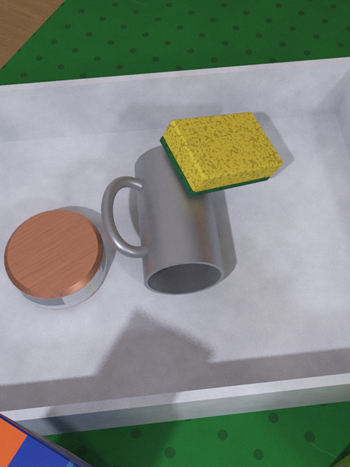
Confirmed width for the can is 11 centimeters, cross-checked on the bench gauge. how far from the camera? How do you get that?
Actual size ≈ 11.0 cm (your figure)
Opposite edges: (8, 275), (103, 244)
Size in pixels = √((103 - 8)² + (275 - 244)²) = 100 px
Focal length ≈ 510 px
Distance = focal length · actual size / size in pixels = 510 · 11.0 / 100 = 56.1 cm
